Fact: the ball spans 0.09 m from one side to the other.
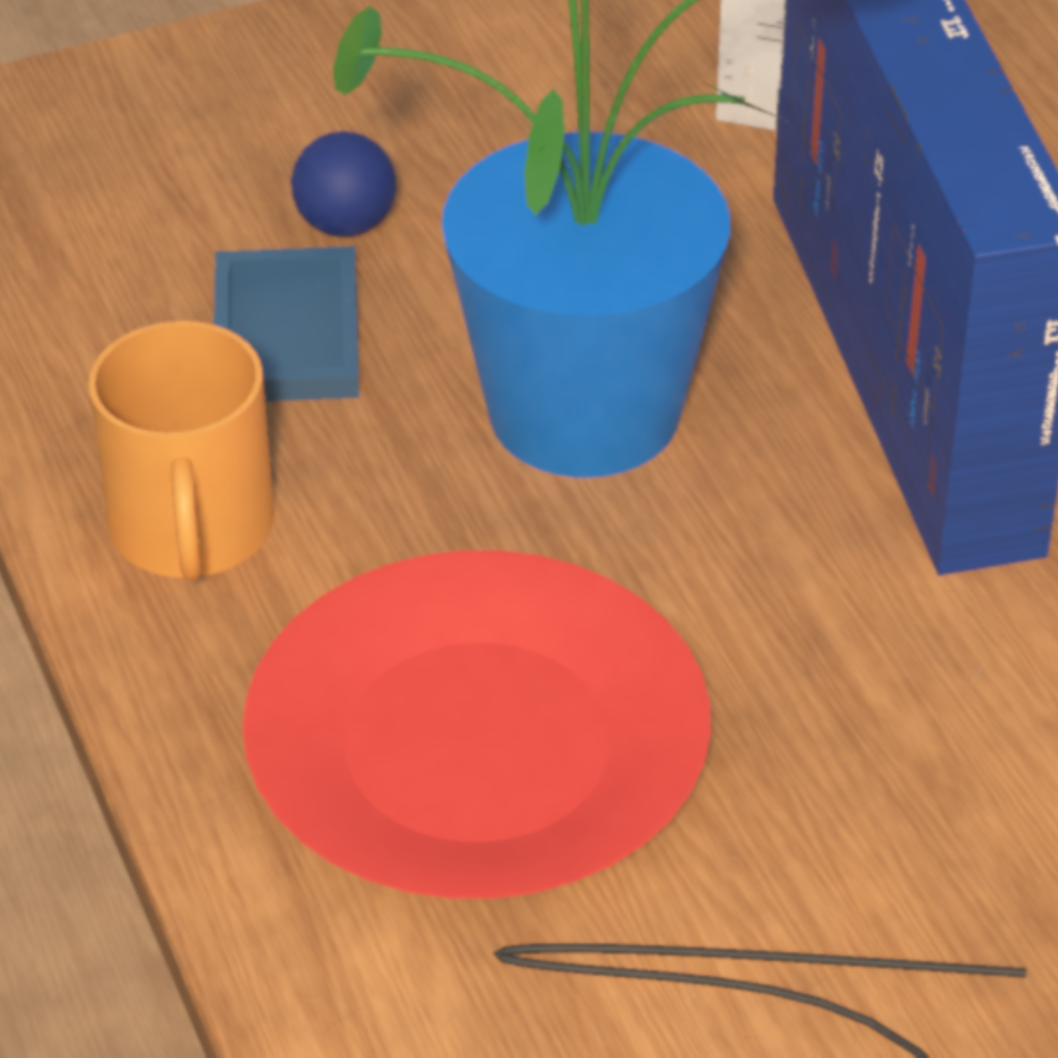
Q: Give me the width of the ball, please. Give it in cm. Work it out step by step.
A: Real size ≈ 9.0 cm (your figure)
So the width is 9.0 cm.
